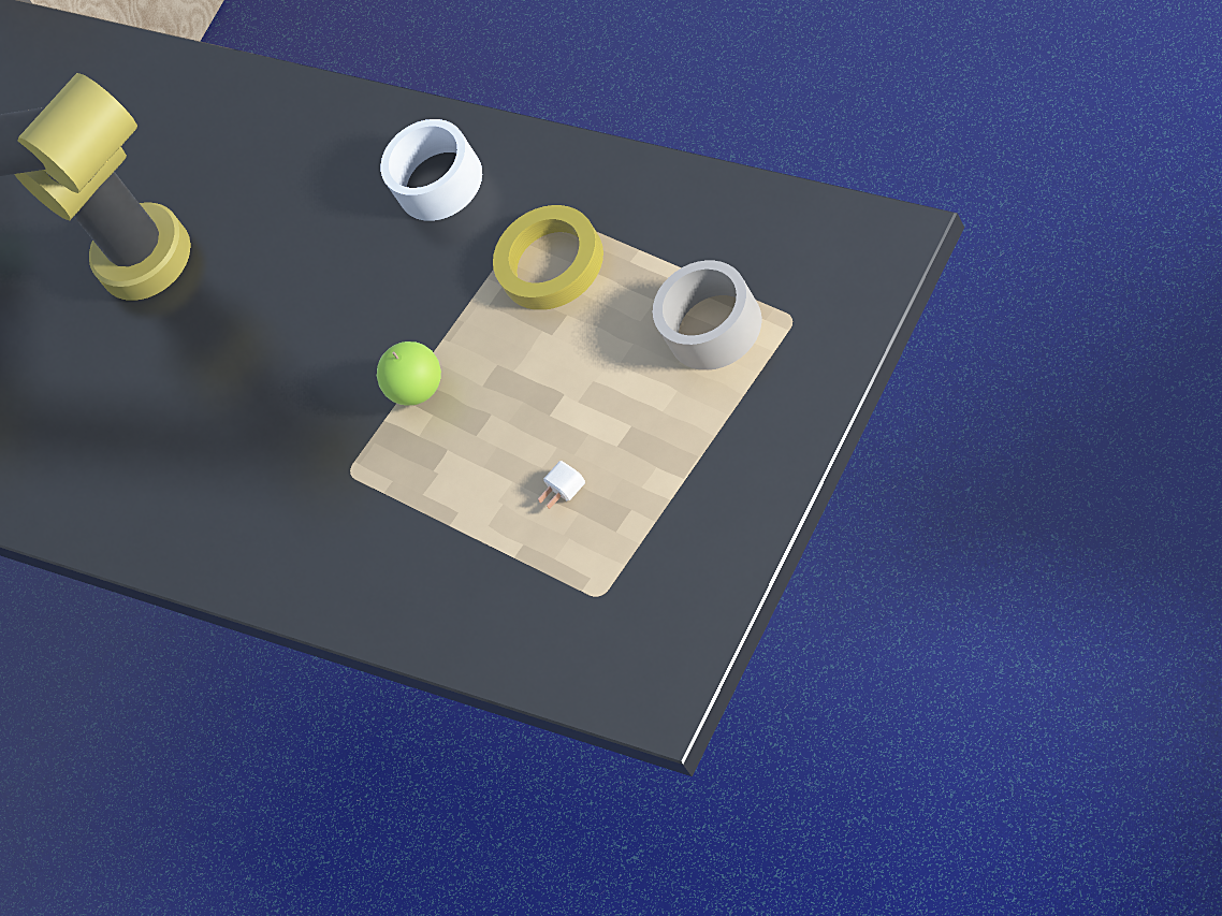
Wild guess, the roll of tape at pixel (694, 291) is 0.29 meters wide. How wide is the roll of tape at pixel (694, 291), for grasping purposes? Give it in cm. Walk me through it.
Depth ≈ 397.2 cm
Edge pixels: (664, 340), (748, 290)
Span in the image = sqrt((748 - 664)^2 + (340 - 290)^2) = 98 px
Focal length ≈ 4100 px
Actual span = depth * span in the image / focal length = 397.2 * 98 / 4100 = 9.5 cm
